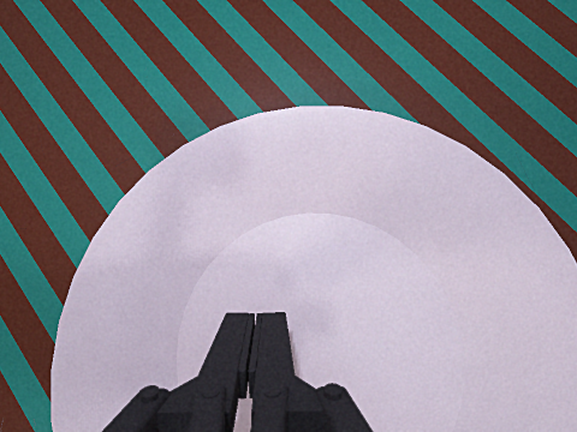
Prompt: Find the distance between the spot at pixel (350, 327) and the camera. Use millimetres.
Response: 152mm

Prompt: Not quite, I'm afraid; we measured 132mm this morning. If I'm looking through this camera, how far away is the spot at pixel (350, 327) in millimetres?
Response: 132mm

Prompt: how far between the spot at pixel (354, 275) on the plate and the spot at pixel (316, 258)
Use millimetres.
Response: 16mm

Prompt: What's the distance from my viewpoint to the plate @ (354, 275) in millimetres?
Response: 136mm

